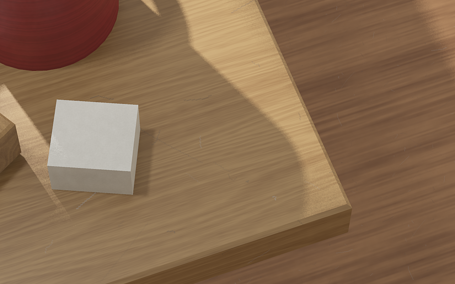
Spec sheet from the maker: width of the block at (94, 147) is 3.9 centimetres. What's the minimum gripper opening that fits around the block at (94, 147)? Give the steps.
Physical size = 3.9 cm (given)
There's nothing to calculate: the width is 3.9 cm.
